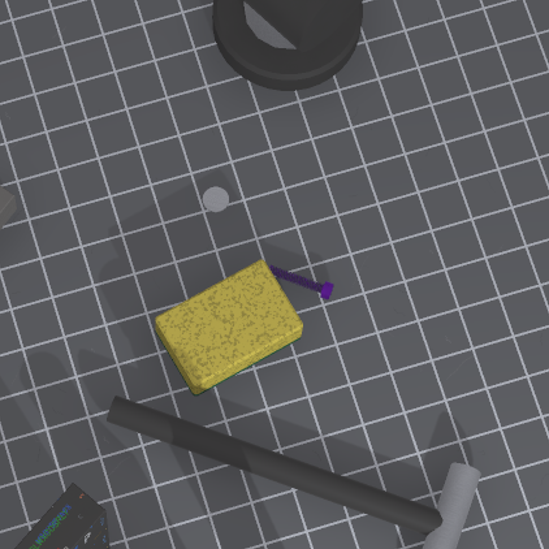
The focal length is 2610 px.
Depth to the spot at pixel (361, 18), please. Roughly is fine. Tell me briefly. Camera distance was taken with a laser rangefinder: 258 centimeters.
Depth: 258 centimeters.
